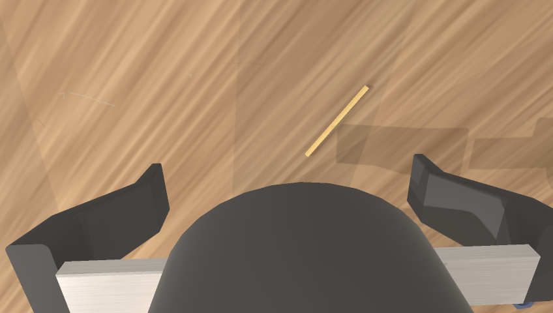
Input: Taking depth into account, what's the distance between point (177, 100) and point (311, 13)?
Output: 0.084 m.
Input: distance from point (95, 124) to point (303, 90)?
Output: 0.119 m.
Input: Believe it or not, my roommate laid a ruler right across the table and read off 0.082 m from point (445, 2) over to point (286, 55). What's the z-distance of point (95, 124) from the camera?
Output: 0.201 m.
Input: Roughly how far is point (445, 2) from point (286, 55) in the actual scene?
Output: 0.082 m.
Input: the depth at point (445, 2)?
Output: 0.175 m.
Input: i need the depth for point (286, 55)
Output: 0.186 m.
